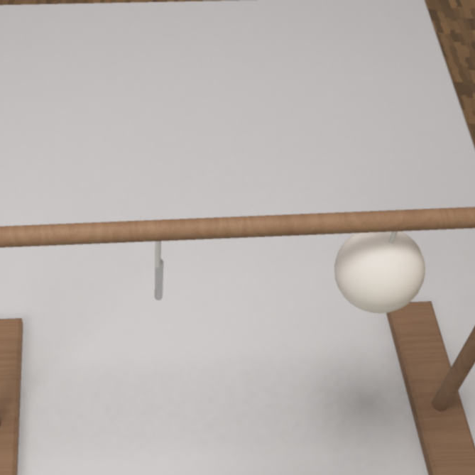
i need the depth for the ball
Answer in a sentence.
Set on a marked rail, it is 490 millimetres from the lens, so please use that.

That's 490 millimetres.

